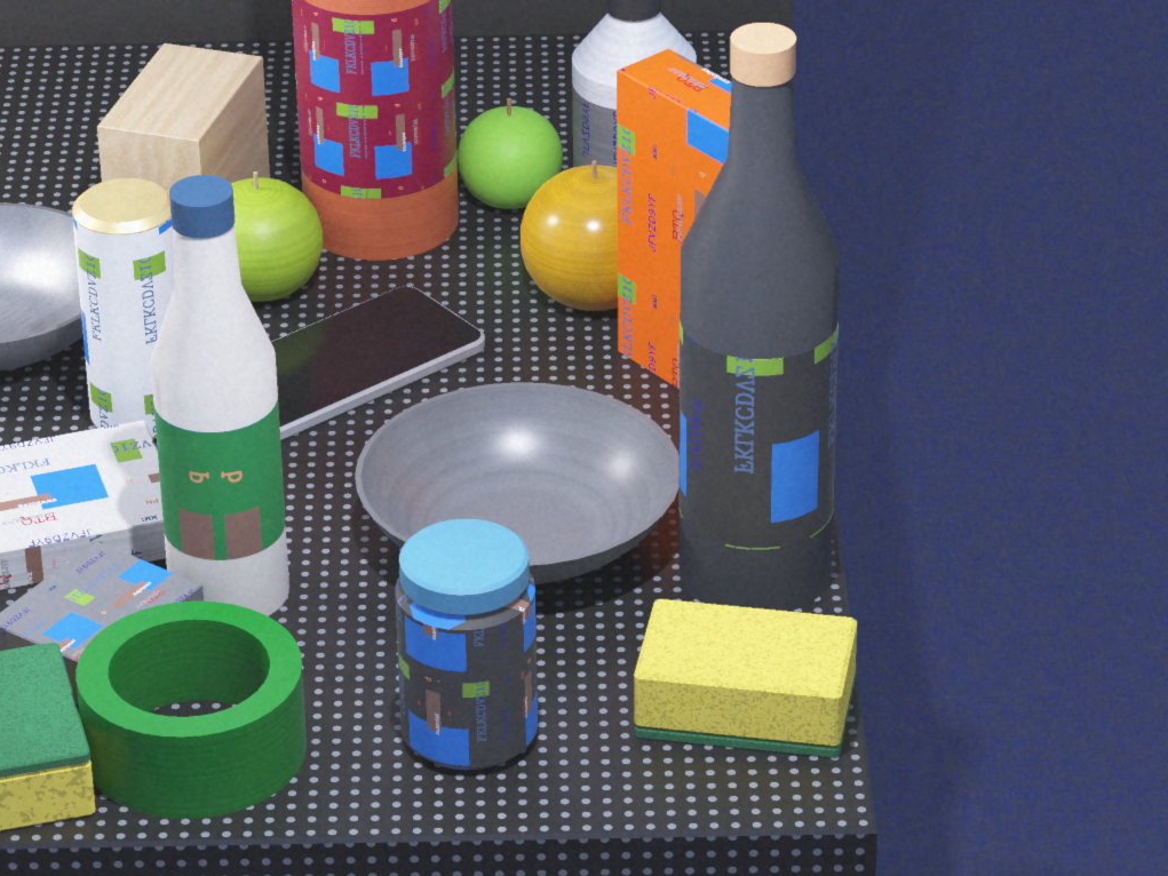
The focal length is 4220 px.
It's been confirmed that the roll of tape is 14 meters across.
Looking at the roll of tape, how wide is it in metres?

About 0.1 meters, going by the photo. Is 14 meters a typo?

